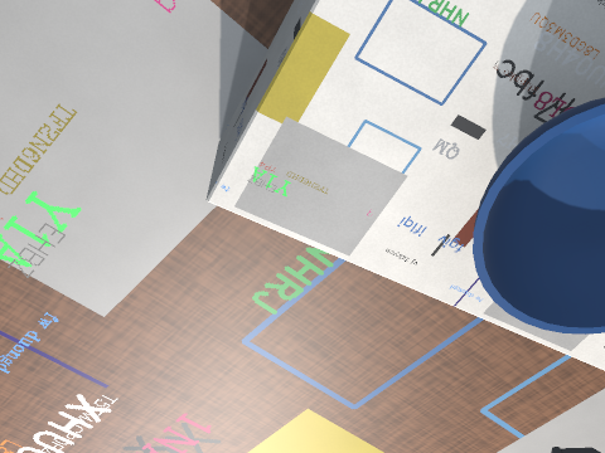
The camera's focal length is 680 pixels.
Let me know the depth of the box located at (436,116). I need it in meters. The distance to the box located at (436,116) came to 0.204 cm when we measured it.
Roughly 0.204 m. The 0.204 cm figure must have the wrong number or unit.
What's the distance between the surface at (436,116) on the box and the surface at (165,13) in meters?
0.097 m
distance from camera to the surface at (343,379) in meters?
0.334 m
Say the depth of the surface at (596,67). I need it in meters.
0.194 m
